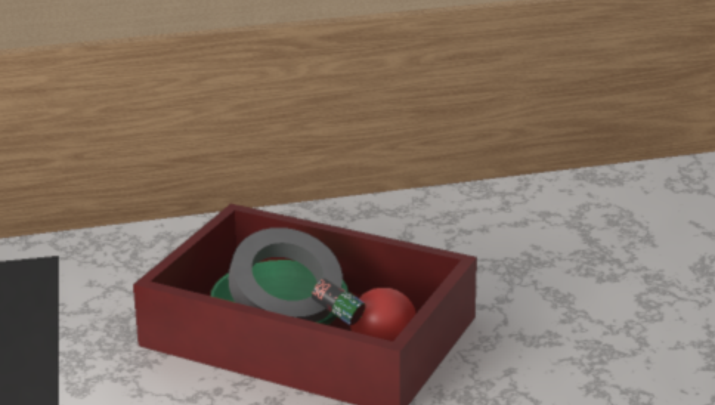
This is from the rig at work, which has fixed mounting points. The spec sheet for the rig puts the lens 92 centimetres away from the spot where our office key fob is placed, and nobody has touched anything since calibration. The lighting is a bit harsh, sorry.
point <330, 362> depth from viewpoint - 141 centimetres
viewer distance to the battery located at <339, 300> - 145 centimetres
